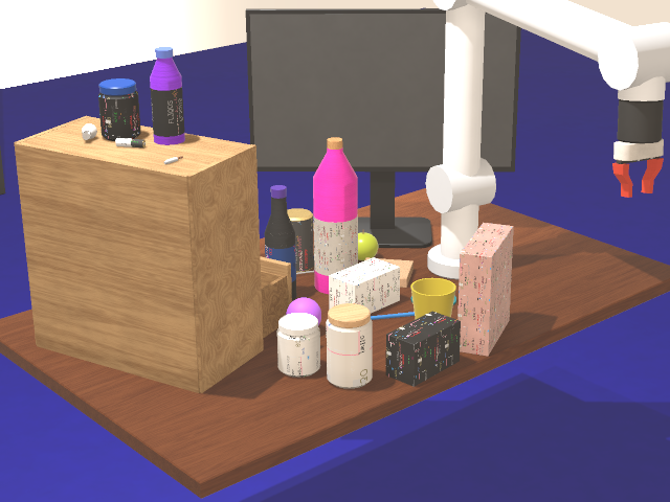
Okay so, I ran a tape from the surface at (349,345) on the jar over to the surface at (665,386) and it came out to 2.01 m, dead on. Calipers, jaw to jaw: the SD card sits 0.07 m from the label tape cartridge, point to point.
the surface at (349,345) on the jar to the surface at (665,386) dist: 2.01 m.
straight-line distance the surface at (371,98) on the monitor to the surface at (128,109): 0.8 m.
